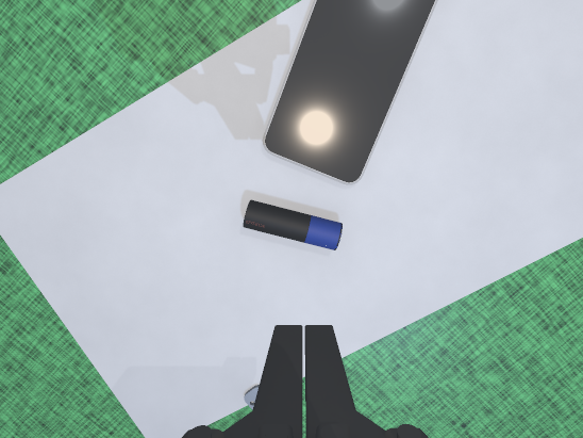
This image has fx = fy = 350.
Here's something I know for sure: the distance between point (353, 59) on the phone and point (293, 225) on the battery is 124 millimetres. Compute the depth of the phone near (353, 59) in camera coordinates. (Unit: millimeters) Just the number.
238
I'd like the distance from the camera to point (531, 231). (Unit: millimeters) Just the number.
266
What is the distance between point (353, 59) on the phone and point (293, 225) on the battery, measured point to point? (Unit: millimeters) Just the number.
124
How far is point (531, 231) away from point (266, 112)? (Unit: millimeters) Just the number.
223
